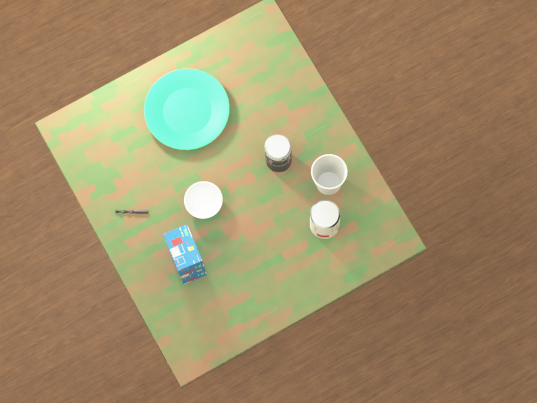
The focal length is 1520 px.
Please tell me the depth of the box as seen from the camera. 11.9 ft.
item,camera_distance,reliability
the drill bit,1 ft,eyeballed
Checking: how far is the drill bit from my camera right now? 12.6 ft.
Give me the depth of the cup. 12.6 ft.
